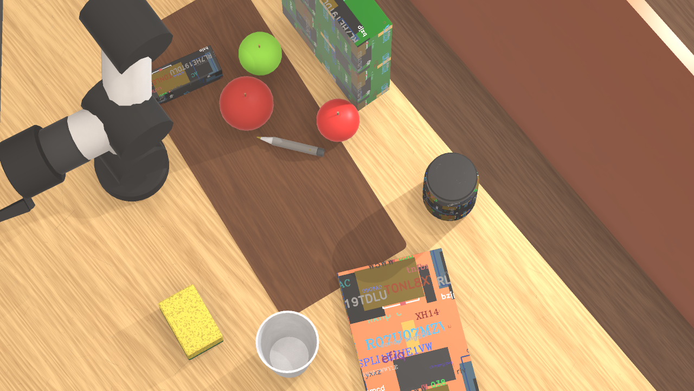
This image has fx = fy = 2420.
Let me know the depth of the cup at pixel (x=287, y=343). approximately 3.49 metres
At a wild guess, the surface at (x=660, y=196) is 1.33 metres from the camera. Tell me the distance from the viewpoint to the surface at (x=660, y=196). approximately 3.97 metres
